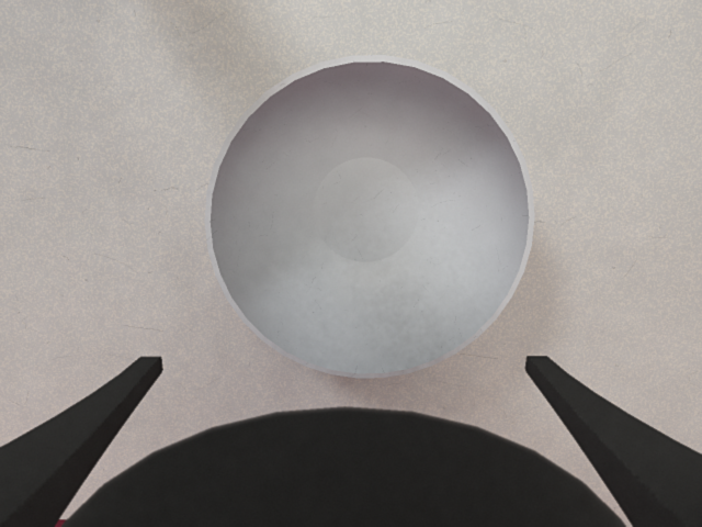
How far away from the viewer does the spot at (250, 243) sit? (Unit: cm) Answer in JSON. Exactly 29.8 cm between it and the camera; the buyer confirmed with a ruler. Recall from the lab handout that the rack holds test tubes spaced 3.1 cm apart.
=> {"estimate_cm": 29.8}
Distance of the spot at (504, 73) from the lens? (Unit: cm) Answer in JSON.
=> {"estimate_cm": 30}
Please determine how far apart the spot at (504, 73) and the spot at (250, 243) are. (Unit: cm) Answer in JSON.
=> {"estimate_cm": 19.9}
